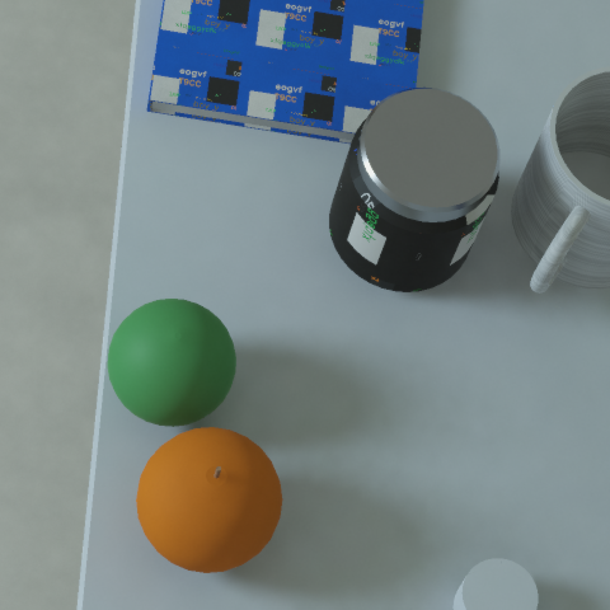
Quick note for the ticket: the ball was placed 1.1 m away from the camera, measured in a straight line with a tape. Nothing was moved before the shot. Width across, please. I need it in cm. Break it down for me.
Depth = 110.0 cm (from the question)
Edge pixels: (126, 407), (216, 317)
Apparent span = √((216 - 126)² + (407 - 317)²) = 127 px
Focal length ≈ 2380 px
True span = depth · apparent span / focal length = 110.0 · 127 / 2380 = 5.9 cm
